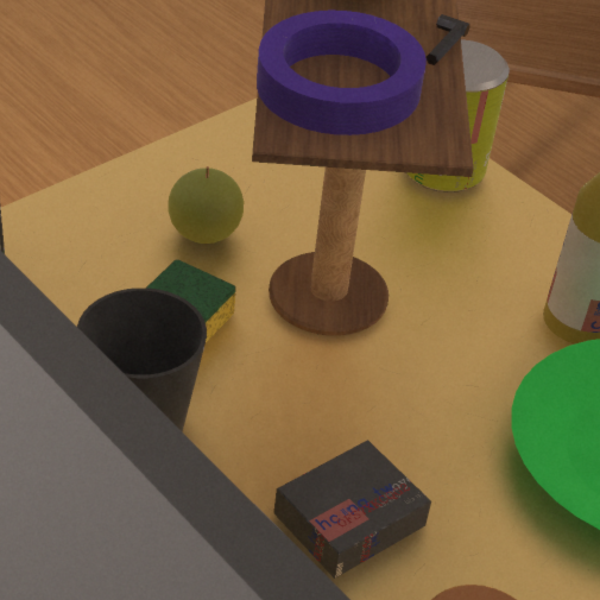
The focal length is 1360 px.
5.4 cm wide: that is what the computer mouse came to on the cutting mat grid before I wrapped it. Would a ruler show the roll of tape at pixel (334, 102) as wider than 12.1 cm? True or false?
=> false
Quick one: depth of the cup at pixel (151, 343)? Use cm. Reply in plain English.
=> Somewhere near 98.1 cm.
